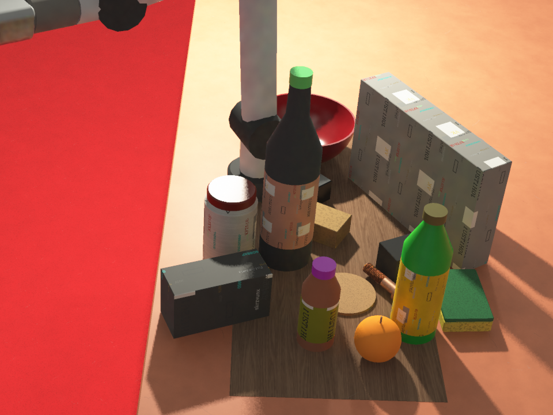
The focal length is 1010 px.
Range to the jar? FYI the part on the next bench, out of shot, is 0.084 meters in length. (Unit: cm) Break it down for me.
True size ≈ 10.8 cm
Opposite edges: (229, 254), (231, 175)
Apparent size = √((231 − 229)² + (254 − 175)²) = 79 px
Distance from the camera = focal length × true size ÷ apparent size = 1010 × 10.8 ÷ 79 = 138.1 cm
